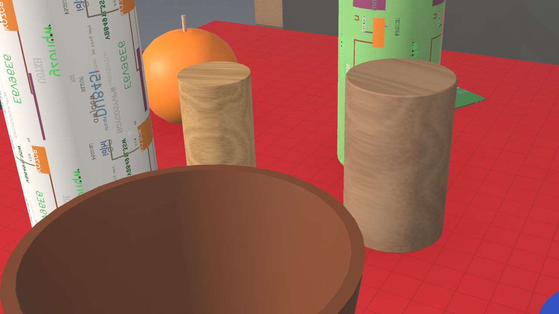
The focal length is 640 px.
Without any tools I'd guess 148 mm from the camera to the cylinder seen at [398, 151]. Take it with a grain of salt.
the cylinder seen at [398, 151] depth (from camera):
264 mm.
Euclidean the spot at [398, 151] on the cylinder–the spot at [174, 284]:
120 mm.
